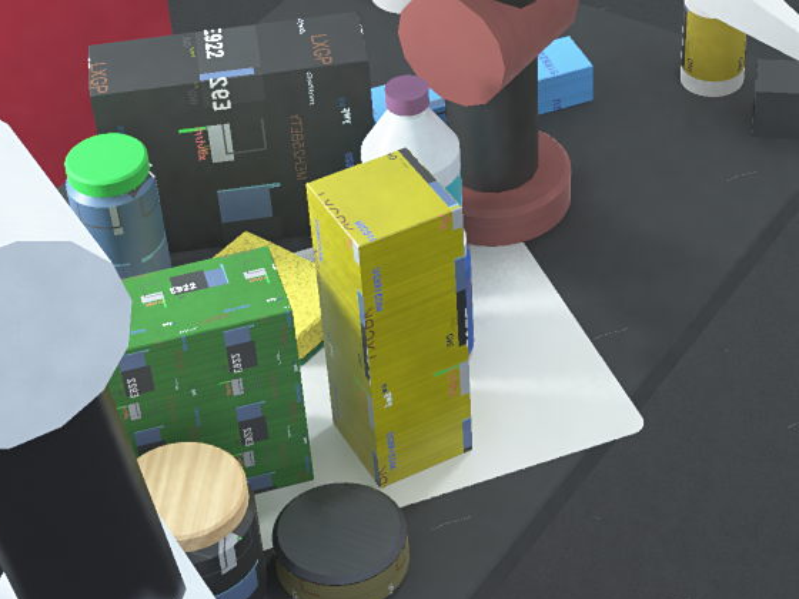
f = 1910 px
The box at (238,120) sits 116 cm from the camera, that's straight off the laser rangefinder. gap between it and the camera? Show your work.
Distance ≈ 116.0 cm (as stated)
There's nothing to calculate: the depth is 116.0 cm.
